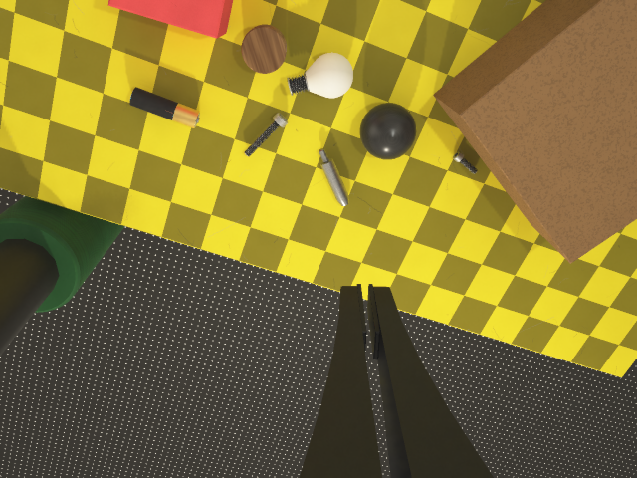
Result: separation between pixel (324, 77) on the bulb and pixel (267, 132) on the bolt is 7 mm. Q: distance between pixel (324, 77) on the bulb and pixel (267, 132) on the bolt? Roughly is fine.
That 7 mm doesn't fit this picture. I'd estimate 7 centimeters.

